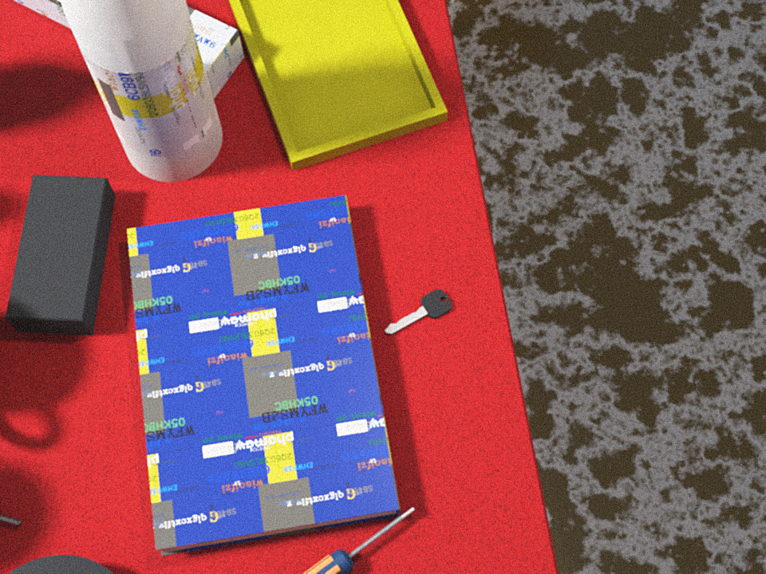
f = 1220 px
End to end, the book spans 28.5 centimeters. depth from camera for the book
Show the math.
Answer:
True size = 28.5 cm (given)
Edge pixels: (225, 214), (279, 535)
Apparent size = sqrt((279 - 225)**2 + (535 - 214)**2) = 326 px
Distance from the camera = focal length * true size / apparent size = 1220 * 28.5 / 326 = 106.7 cm
